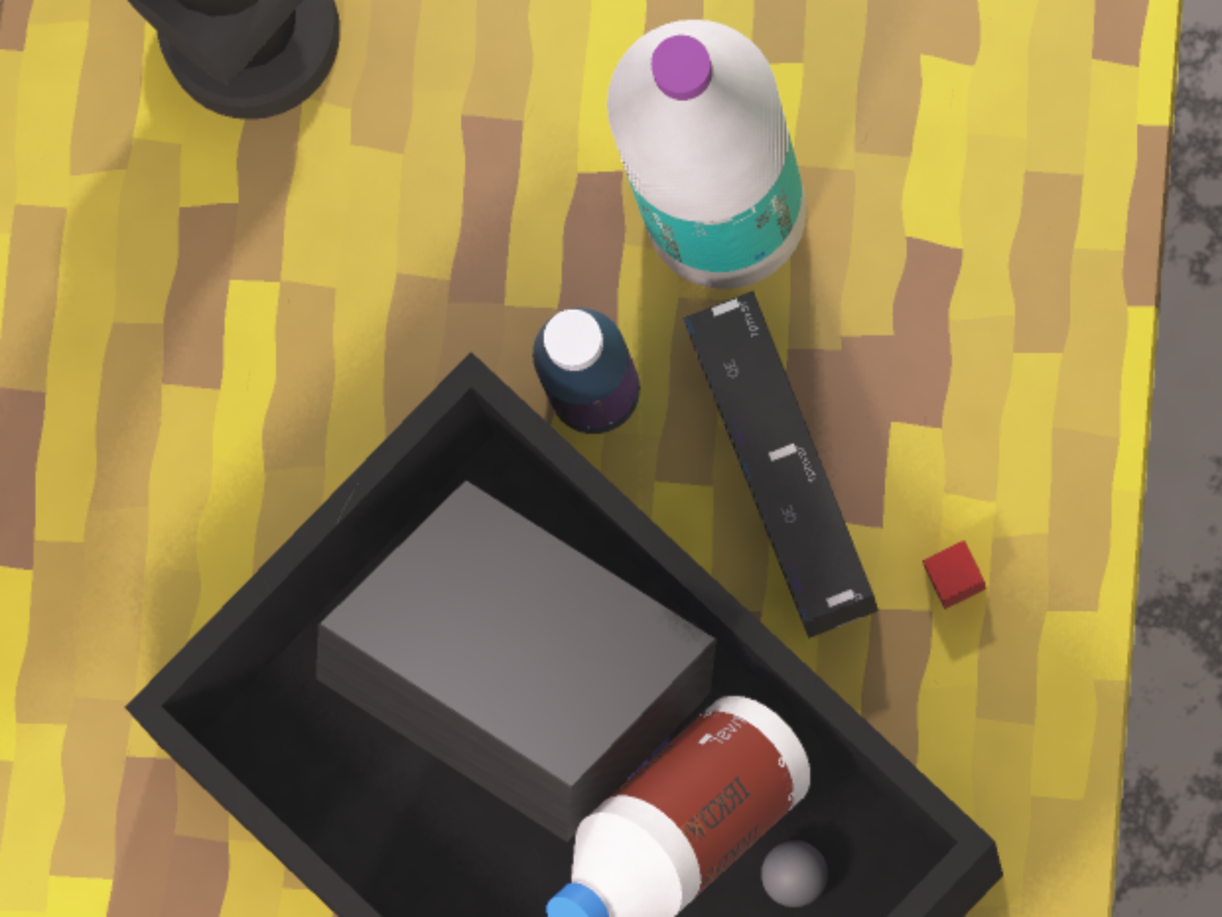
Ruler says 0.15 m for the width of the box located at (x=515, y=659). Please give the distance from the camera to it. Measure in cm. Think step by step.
True size = 15.0 cm (as stated)
Opposite edges: (377, 568), (653, 748)
Apparent size = √((653 - 377)² + (748 - 568)²) = 330 px
Focal length ≈ 7400 px
Distance from the camera = focal length · true size / apparent size = 7400 · 15.0 / 330 = 336.4 cm
